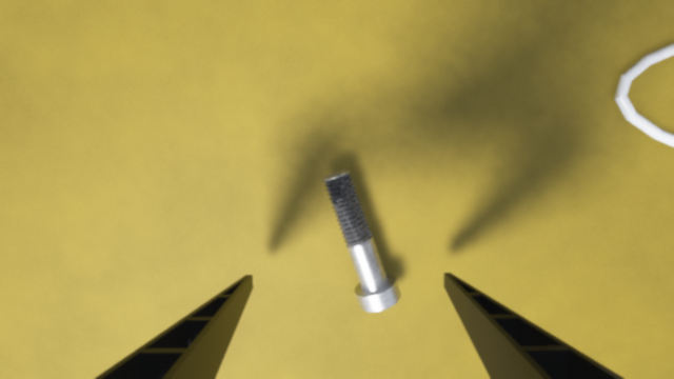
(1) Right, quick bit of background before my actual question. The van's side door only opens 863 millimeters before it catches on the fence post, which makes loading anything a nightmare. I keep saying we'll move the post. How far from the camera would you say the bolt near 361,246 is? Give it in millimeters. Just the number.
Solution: 147
